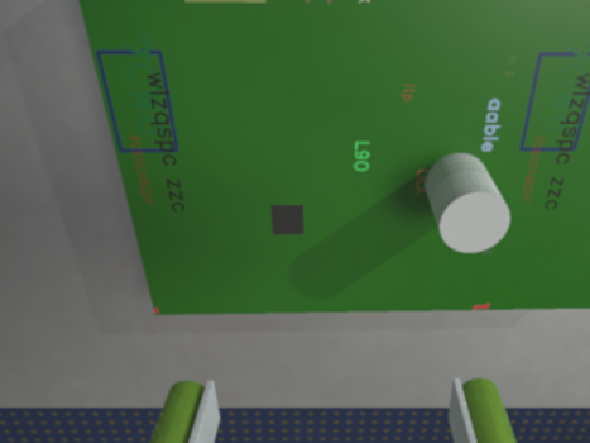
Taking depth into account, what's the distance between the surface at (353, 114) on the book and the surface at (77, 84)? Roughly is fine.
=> About 5 in.
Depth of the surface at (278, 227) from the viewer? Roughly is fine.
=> About 11 in.
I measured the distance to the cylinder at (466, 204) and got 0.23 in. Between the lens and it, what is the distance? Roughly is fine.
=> Roughly 9 in. The 0.23 in figure must have the wrong number or unit.
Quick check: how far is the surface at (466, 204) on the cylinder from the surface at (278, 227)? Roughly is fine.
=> About 4 in.
